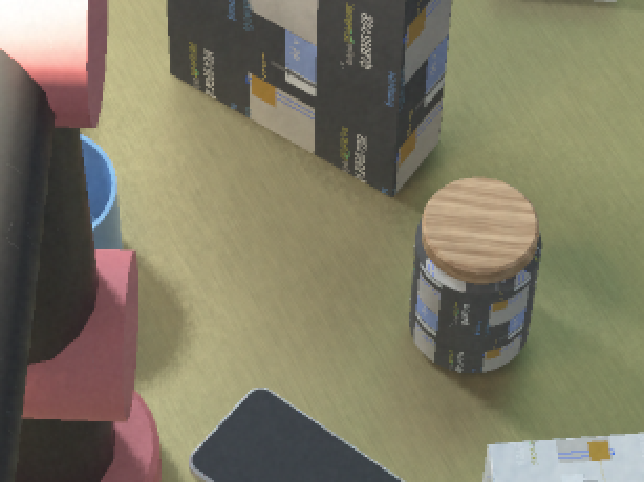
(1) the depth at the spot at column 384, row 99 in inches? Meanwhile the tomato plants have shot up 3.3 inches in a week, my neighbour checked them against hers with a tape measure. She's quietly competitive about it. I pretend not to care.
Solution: roughly 60.9 inches
